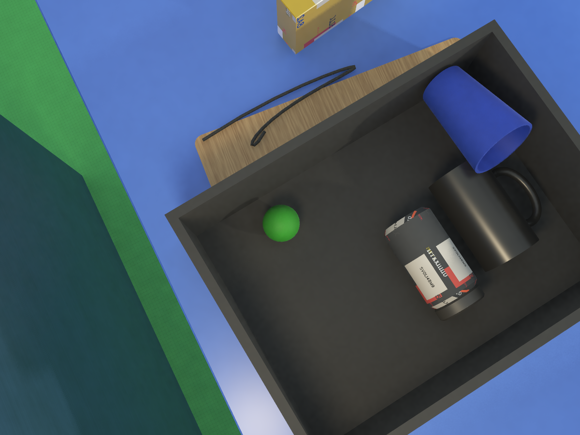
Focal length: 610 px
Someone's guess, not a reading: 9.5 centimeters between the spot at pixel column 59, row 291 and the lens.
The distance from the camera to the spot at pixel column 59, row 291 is 99.6 centimeters.
